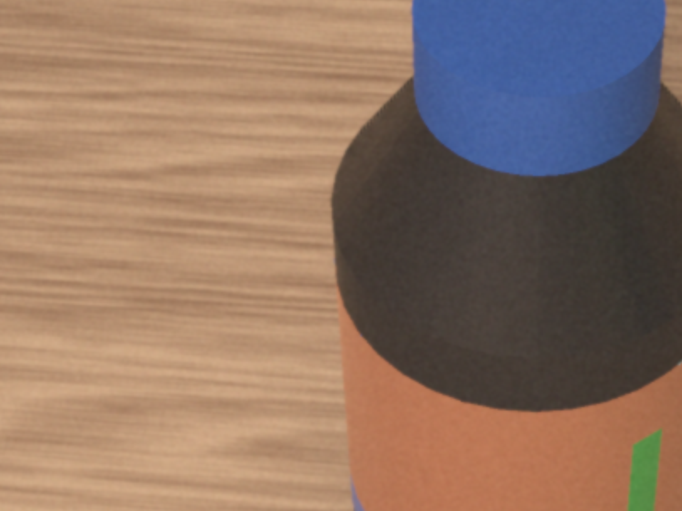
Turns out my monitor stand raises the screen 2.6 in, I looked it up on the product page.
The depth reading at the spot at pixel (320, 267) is 15.4 in.
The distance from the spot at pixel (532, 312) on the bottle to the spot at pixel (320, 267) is 4.6 in.
